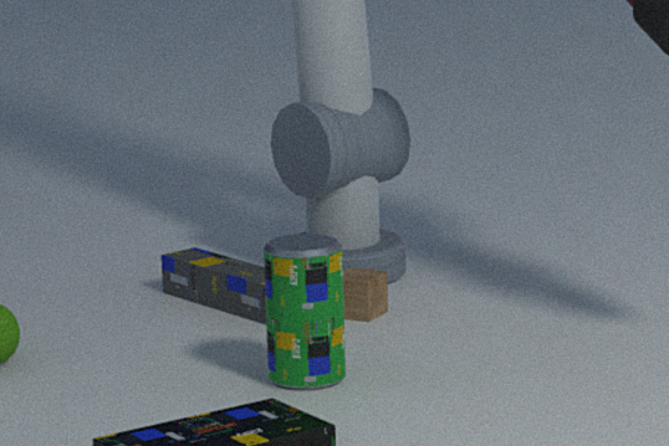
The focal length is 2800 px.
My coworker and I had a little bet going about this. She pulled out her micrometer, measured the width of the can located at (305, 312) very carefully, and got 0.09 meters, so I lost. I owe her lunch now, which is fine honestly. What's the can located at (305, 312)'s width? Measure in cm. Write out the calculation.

Physical span = 9.0 cm (given)
No estimate is needed, so the answer is 9.0 cm.
